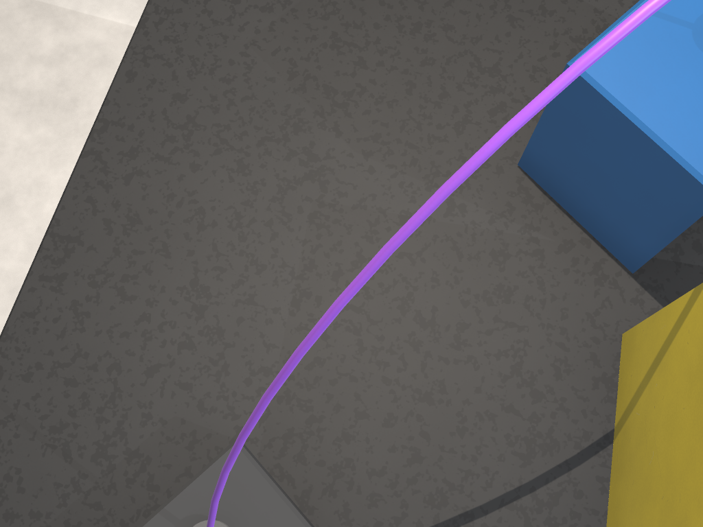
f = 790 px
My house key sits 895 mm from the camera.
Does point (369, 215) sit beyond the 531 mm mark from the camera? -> No
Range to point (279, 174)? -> The depth of point (279, 174) is 457 mm.
